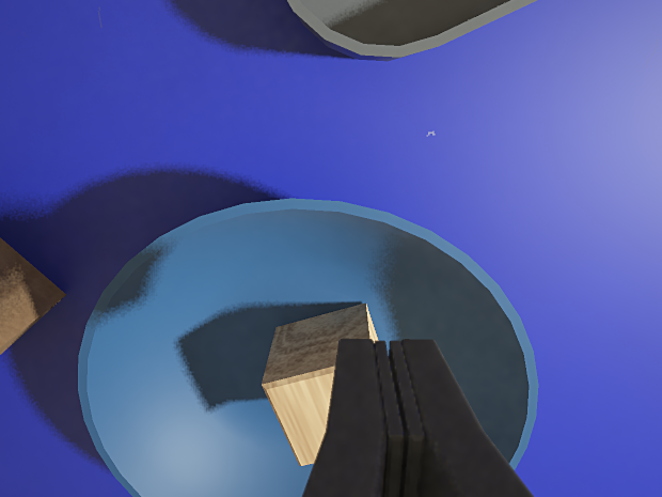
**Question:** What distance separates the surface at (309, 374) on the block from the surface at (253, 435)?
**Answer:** 2.9 inches

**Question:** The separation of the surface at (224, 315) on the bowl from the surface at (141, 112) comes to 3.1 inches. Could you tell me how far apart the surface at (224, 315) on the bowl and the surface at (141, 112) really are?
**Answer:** 3.1 inches

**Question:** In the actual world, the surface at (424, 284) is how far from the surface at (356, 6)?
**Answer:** 3.6 inches

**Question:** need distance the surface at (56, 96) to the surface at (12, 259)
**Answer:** 2.5 inches

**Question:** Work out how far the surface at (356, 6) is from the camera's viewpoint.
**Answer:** 5.1 inches

